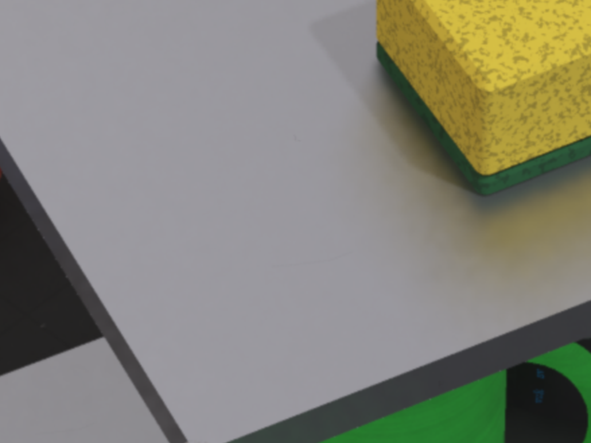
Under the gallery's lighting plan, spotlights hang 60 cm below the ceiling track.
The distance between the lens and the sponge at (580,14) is 92.5 cm.
